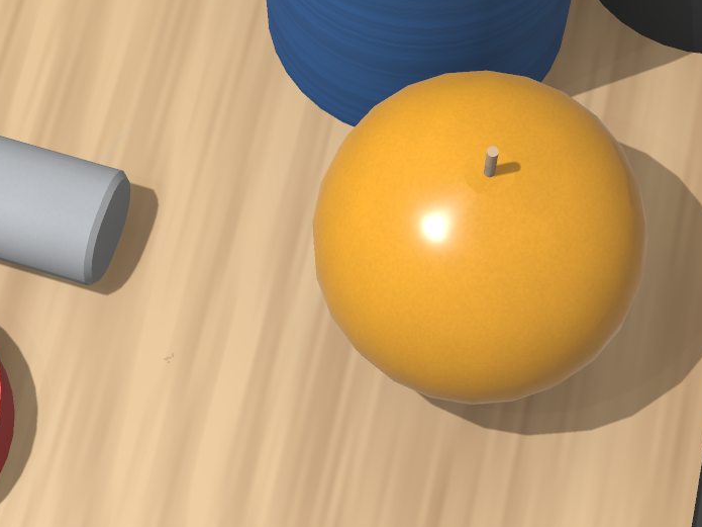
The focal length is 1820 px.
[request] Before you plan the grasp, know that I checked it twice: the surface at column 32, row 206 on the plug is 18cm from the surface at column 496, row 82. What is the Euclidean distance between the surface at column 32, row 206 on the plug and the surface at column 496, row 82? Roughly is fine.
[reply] I'll go with the given 18cm.
